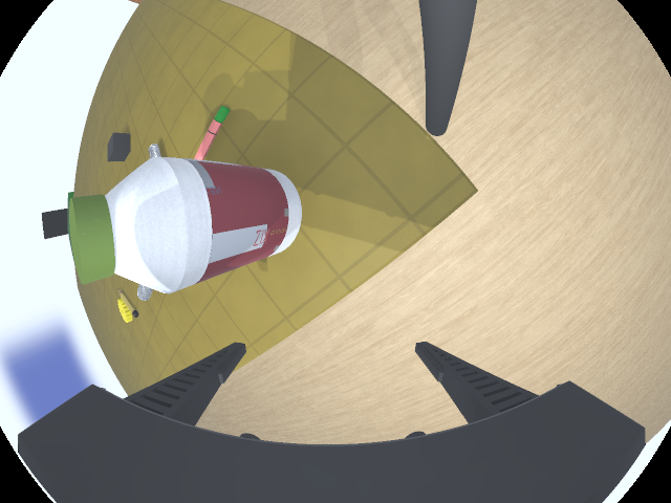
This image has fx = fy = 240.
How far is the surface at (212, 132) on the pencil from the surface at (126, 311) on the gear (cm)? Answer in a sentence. It's about 37.9 cm.
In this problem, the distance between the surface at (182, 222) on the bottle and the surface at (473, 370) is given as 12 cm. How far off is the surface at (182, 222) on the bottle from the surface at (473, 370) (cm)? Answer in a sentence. The stated value is 12 cm.
